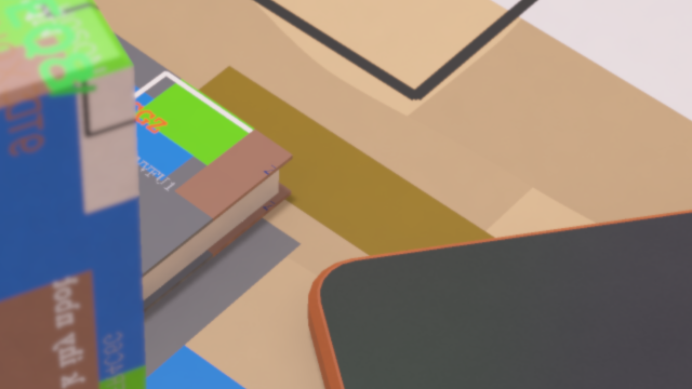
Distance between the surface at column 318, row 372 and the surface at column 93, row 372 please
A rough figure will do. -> ~7 inches
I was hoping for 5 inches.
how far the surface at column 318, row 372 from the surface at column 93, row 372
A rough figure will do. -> ~7 inches
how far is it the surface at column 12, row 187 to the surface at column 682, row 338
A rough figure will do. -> ~9 inches
